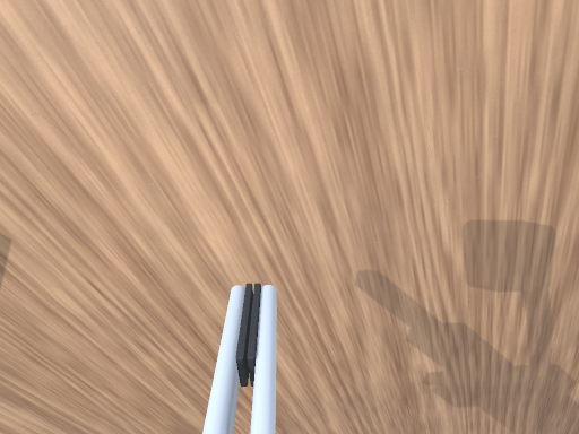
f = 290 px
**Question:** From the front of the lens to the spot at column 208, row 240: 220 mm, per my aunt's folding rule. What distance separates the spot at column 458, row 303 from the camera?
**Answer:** 271 mm

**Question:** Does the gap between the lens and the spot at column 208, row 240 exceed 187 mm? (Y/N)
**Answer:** Y

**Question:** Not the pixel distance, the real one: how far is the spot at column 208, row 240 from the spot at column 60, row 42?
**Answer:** 143 mm

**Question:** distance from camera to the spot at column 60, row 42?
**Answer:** 150 mm

